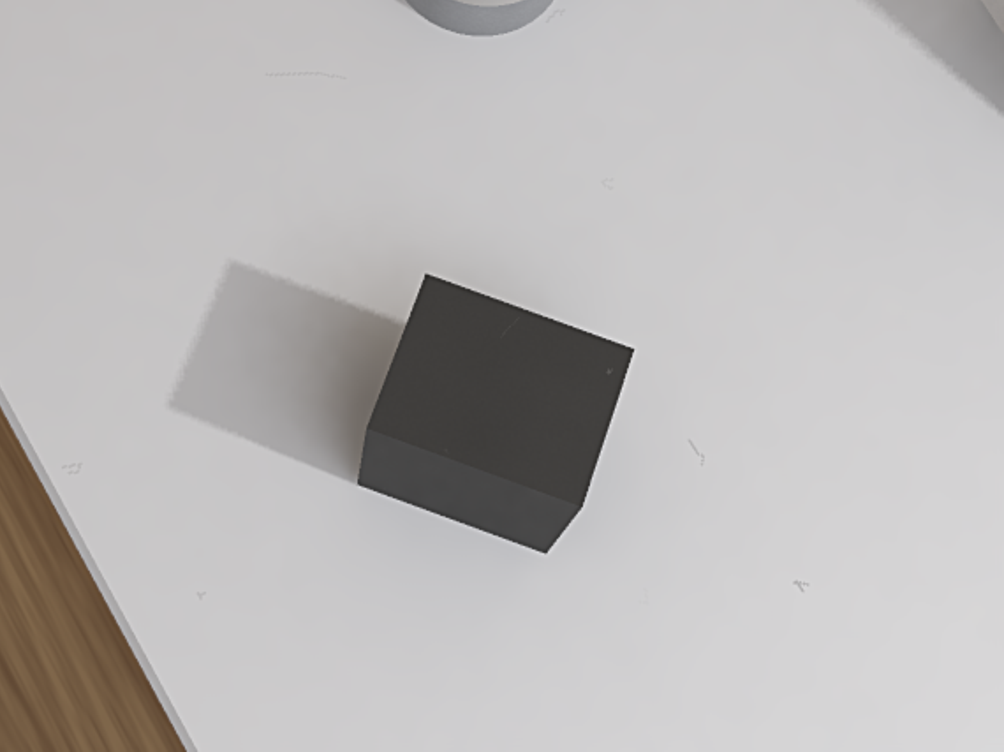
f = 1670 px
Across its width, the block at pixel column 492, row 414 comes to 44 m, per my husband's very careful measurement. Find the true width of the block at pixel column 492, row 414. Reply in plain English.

Roughly 44 millimeters. The 44 m figure must have the wrong number or unit.

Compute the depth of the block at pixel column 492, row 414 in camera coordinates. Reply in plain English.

Approximately 327 millimeters.

